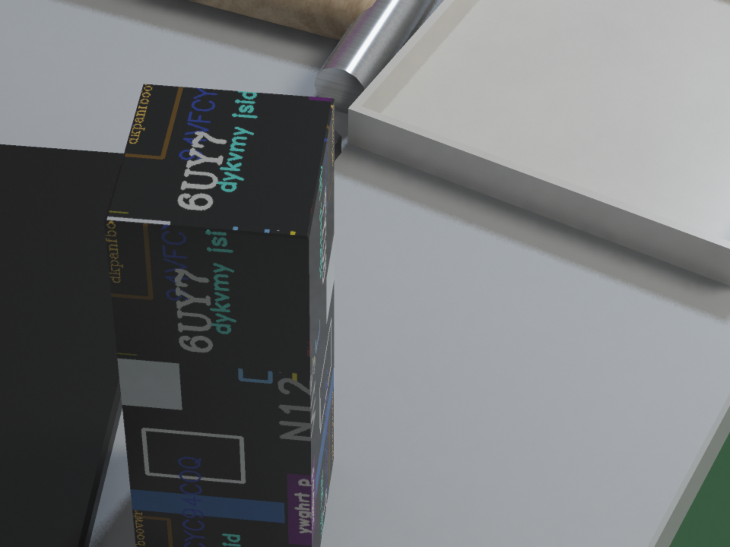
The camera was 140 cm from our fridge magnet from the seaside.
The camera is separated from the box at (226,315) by 74 cm.
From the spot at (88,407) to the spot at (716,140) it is 33 cm.
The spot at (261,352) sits 75 cm from the camera.
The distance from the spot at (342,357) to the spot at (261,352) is 19 cm.
